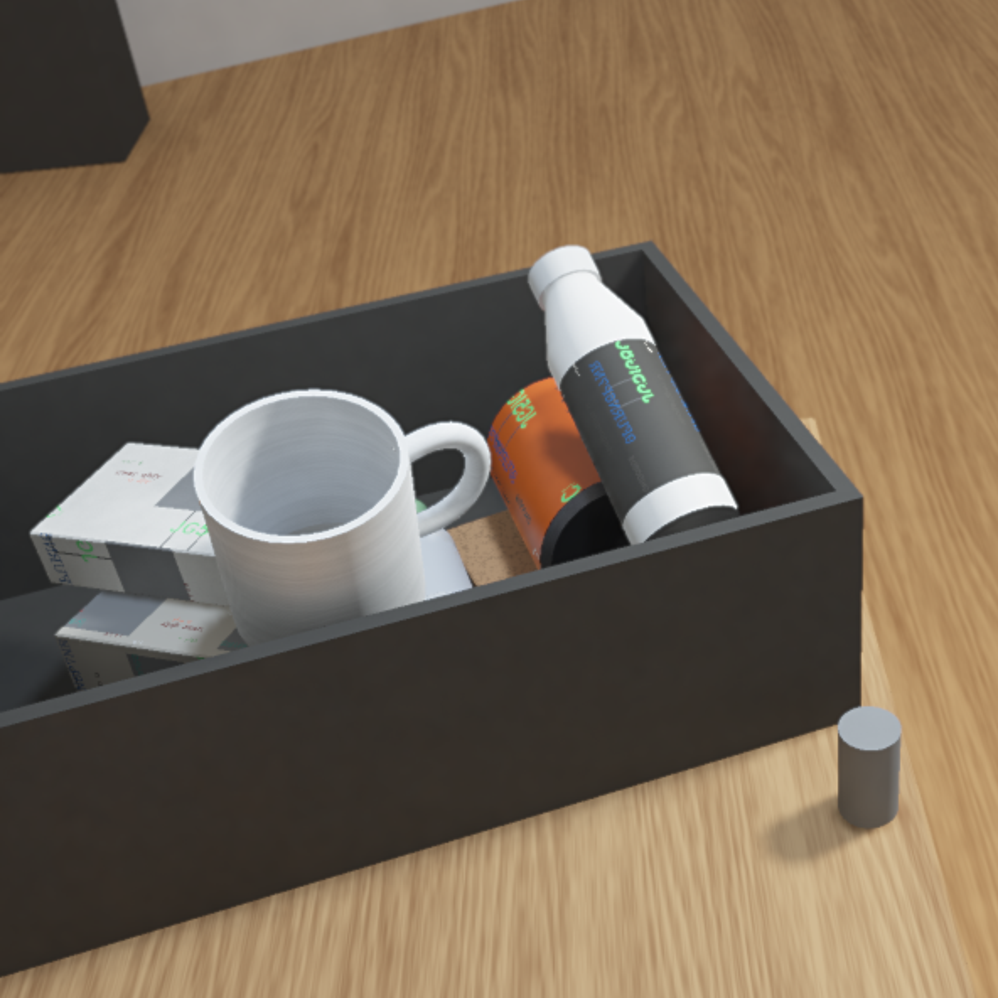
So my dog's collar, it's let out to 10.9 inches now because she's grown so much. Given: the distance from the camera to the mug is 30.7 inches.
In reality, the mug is 5.9 inches wide.
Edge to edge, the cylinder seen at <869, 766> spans 1.2 inches.
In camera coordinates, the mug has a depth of 30.7 inches.
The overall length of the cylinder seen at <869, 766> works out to 2.6 inches.
